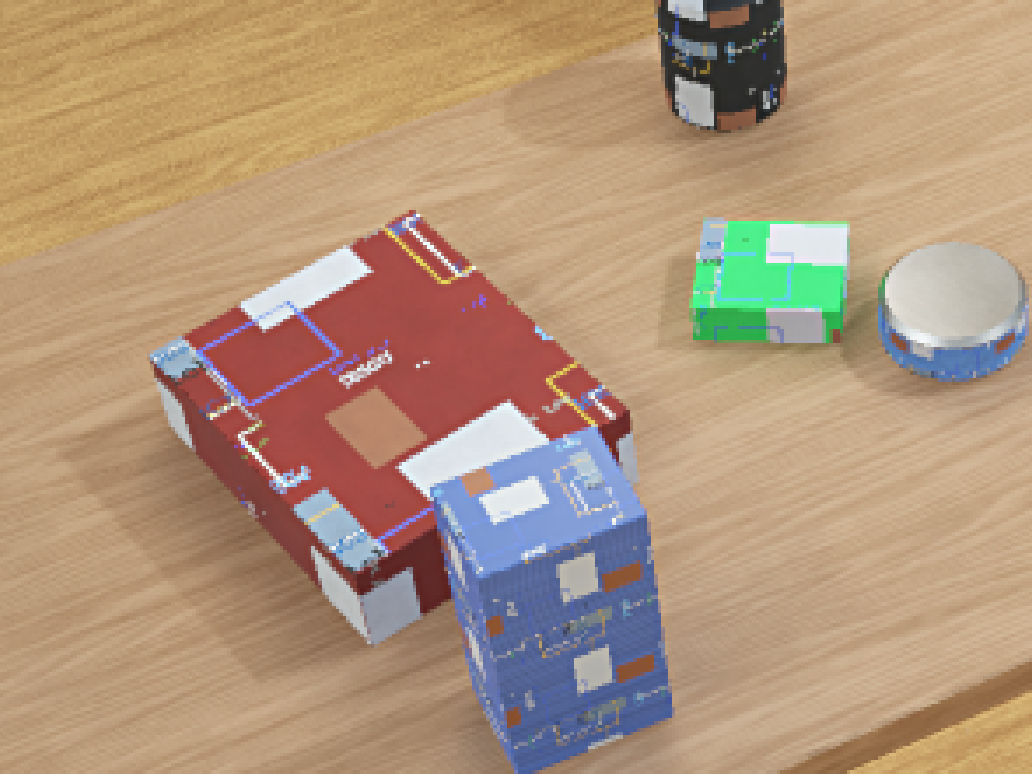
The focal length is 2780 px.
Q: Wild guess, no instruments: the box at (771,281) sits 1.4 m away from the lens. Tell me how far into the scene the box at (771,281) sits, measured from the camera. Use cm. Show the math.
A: True size ≈ 8.7 cm
Edge pixels: (694, 281), (844, 281)
Size in pixels = 844 - 694 = 150 px
Distance from the camera = focal length · true size / size in pixels = 2780 · 8.7 / 150 = 161.2 cm
